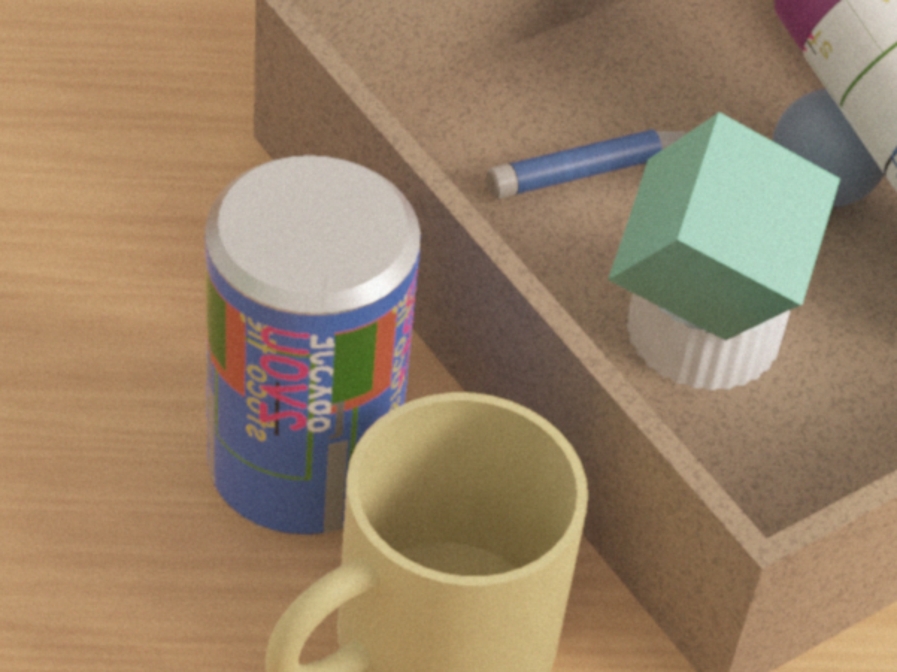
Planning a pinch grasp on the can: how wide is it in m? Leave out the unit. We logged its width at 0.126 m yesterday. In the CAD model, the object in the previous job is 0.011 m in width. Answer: 0.126
